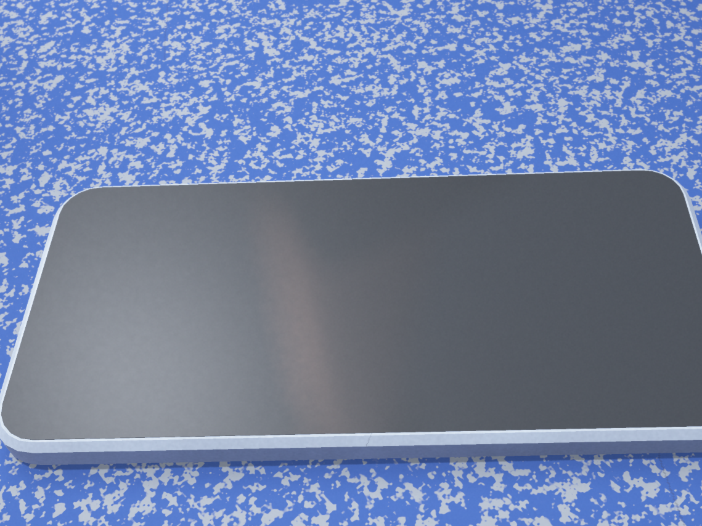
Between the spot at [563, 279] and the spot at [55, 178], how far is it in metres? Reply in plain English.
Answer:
The straight-line distance between the spot at [55, 178] and the spot at [563, 279] is 0.131 metres.
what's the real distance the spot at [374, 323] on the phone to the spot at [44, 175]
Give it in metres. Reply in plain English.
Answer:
Measured point to point, the spot at [374, 323] on the phone and the spot at [44, 175] are 0.103 metres apart.
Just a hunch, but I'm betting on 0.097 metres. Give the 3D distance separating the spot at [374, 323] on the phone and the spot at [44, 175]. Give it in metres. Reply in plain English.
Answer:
As the crow flies, the spot at [374, 323] on the phone to the spot at [44, 175] is 0.103 metres.
